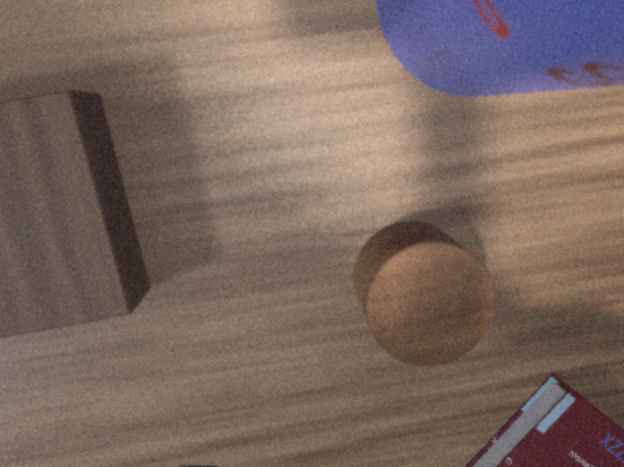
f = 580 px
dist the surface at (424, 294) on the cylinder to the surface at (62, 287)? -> 8.9 centimetres
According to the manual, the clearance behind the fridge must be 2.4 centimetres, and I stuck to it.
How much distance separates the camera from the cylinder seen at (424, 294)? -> 14.2 centimetres
